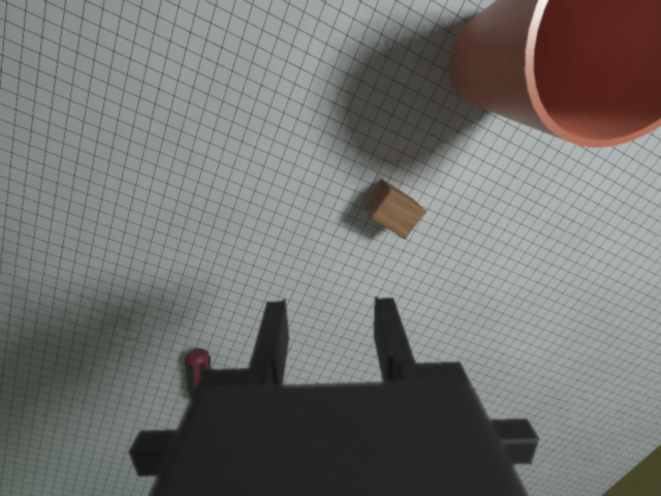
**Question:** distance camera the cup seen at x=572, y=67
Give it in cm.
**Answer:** 18.9 cm

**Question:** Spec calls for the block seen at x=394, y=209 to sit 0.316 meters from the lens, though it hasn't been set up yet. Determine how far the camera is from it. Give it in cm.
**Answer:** 22.3 cm

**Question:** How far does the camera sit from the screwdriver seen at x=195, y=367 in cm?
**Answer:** 28 cm

